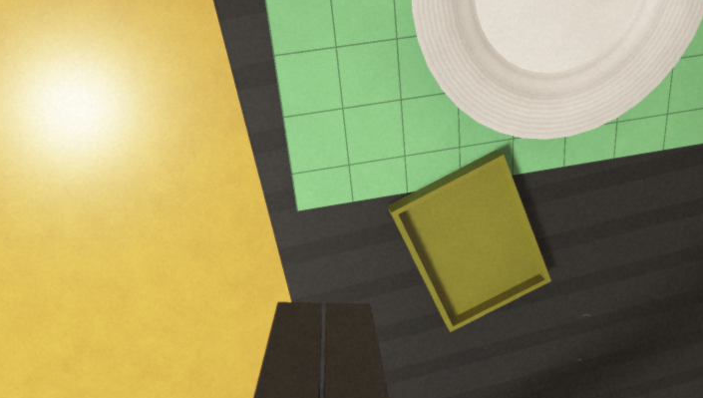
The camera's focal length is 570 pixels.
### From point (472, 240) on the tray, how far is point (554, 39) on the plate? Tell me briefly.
Just about 158 millimeters.

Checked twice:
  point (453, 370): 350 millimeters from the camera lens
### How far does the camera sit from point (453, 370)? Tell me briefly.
That's 350 millimeters.

